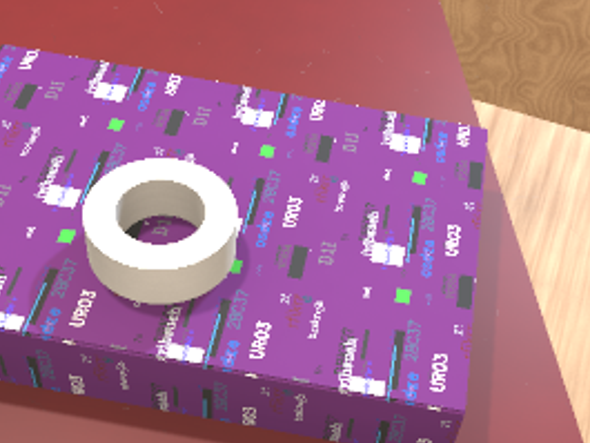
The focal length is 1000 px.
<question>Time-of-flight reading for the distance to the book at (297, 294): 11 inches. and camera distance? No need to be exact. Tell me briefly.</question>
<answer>You said it's 11 inches.</answer>
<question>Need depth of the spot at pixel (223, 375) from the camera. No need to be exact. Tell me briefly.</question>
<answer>10 inches.</answer>
